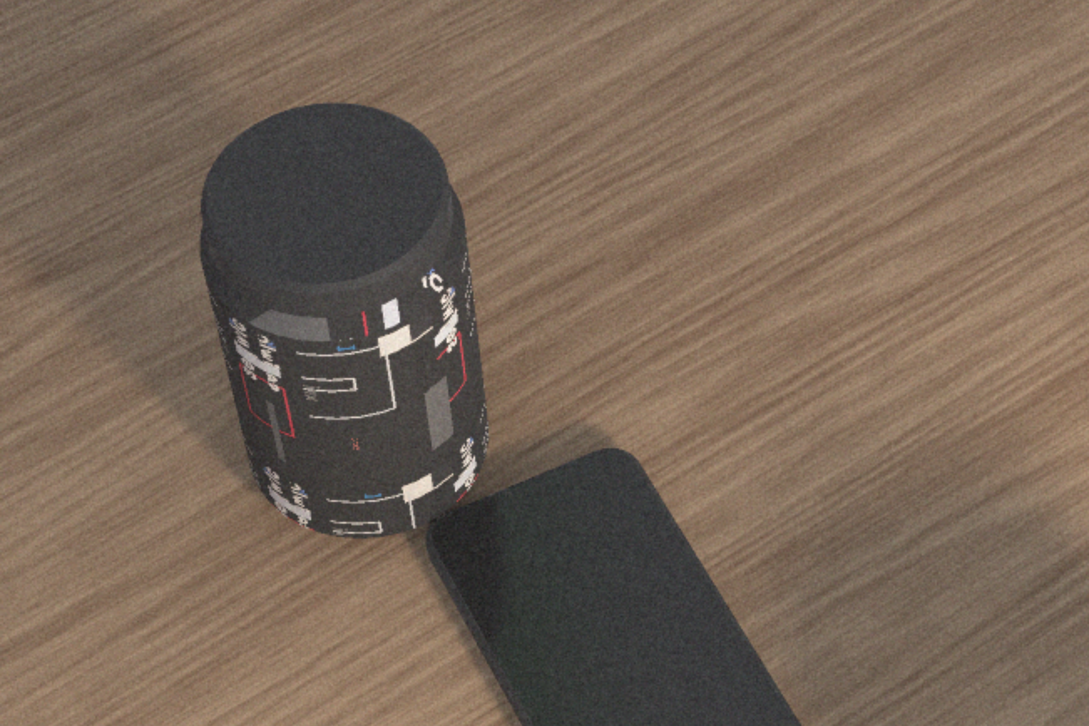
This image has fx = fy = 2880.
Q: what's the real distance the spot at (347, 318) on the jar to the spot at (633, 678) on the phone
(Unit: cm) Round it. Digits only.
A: 15
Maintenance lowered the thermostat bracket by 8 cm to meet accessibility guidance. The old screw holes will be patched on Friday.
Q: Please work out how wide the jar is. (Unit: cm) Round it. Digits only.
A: 8
